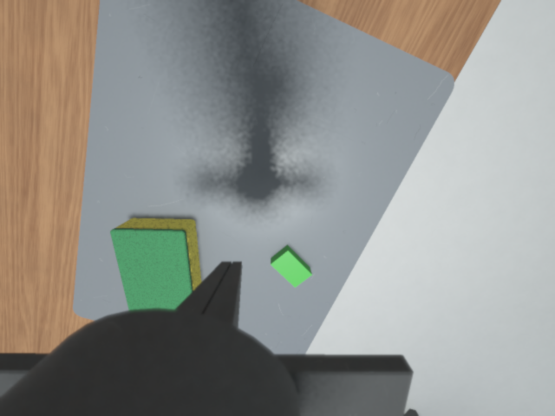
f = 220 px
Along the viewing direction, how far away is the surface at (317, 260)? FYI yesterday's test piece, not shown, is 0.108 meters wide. The camera is 0.261 meters from the surface at (317, 260).
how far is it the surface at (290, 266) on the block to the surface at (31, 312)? The distance is about 0.347 meters.
